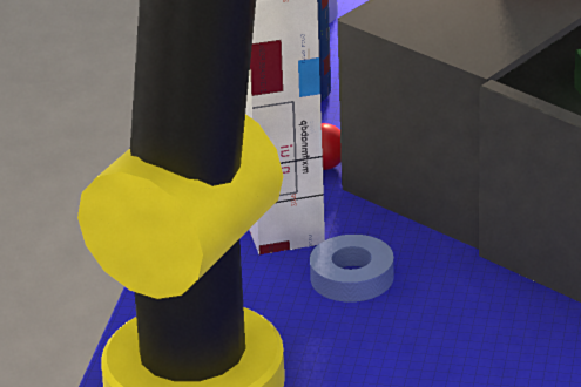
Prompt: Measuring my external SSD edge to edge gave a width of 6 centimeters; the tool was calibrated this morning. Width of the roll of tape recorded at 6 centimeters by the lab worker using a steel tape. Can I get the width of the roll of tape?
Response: 6 centimeters.

